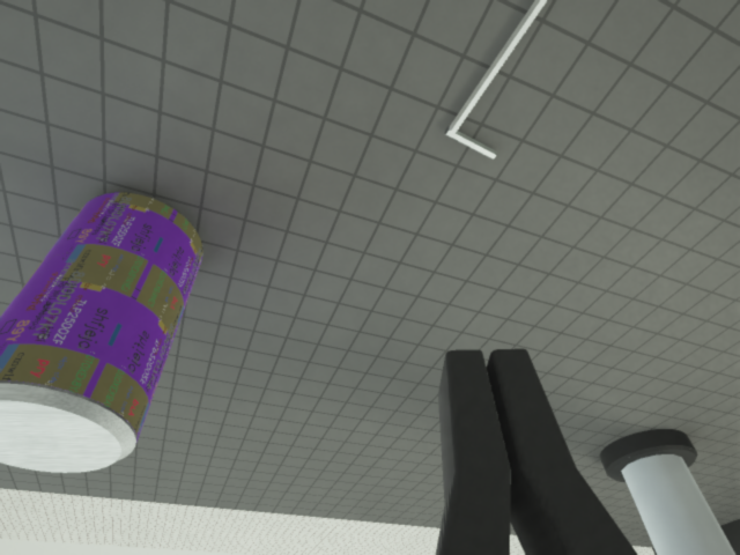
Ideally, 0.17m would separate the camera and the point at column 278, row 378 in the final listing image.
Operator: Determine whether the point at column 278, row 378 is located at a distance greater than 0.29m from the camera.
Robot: Yes
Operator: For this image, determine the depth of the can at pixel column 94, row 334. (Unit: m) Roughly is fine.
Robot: Around 0.17m
